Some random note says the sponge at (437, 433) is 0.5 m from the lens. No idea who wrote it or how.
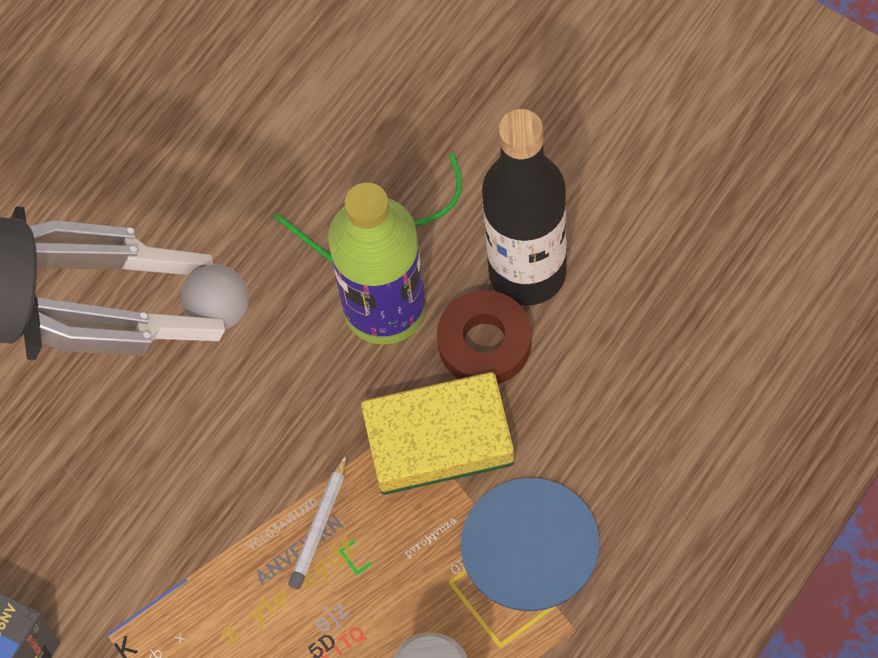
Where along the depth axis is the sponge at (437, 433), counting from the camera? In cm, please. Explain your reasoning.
Physical span ≈ 10.1 cm
Edge pixels: (370, 448), (505, 418)
Apparent span = √((505 - 370)² + (448 - 418)²) = 138 px
Focal length ≈ 2540 px
Distance = focal length × physical span / apparent span = 2540 × 10.1 / 138 = 185.9 cm
